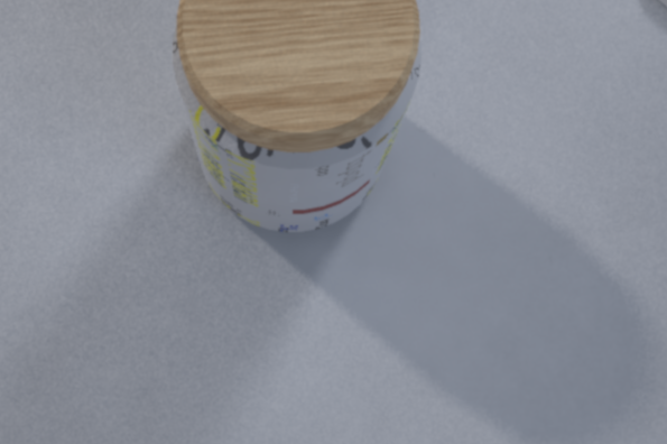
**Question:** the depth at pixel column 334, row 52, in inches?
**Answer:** 10.4 inches

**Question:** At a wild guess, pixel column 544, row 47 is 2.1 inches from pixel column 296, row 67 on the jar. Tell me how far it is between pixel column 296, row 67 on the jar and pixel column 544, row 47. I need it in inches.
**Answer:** 6.7 inches

